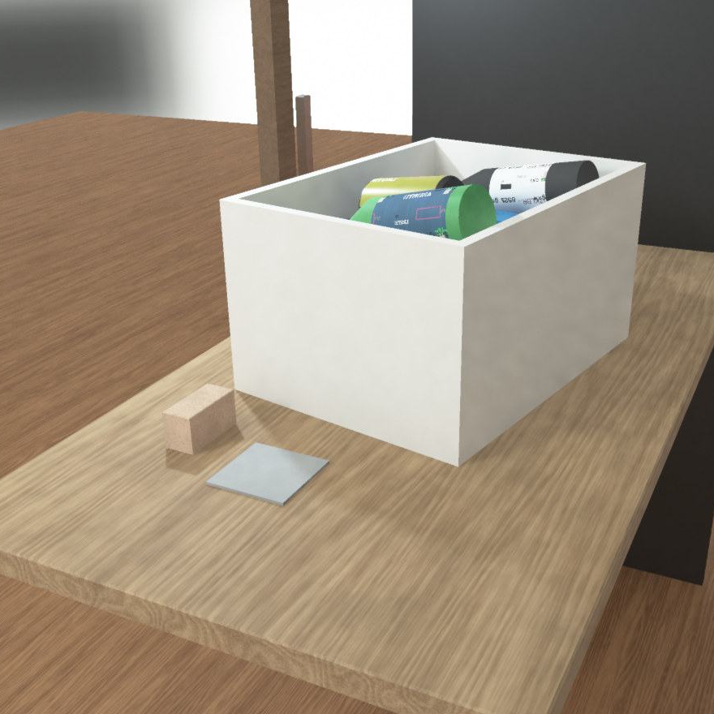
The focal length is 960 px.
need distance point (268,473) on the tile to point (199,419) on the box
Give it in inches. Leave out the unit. 3.8
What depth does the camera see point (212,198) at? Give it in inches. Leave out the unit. 175.9
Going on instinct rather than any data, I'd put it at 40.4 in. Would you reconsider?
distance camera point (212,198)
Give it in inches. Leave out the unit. 175.9
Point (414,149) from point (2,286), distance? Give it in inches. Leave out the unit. 98.5
